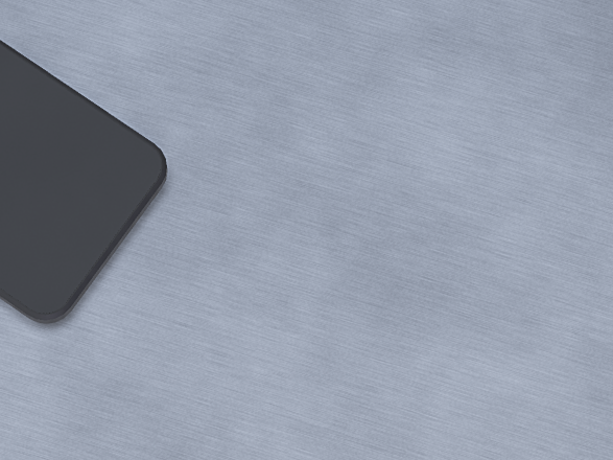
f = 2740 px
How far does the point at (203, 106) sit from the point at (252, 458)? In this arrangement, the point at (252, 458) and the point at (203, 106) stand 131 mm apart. Using the given value, 131 mm.
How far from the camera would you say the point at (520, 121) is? Depth: 999 mm.
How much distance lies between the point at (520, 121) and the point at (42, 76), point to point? It comes to 175 mm.
